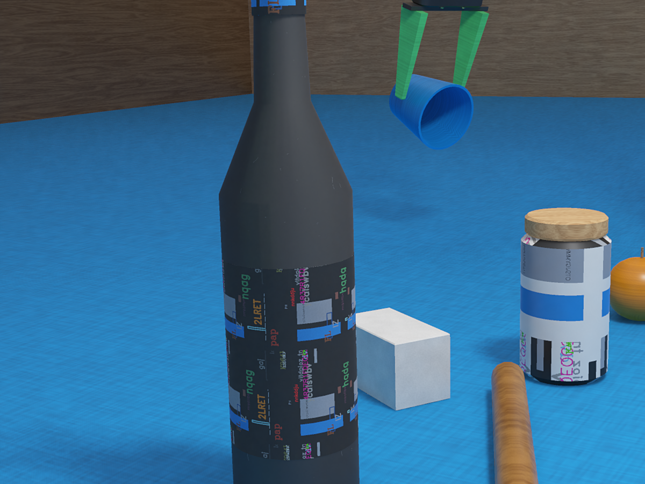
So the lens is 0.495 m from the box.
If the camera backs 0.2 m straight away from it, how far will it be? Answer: 0.695 m
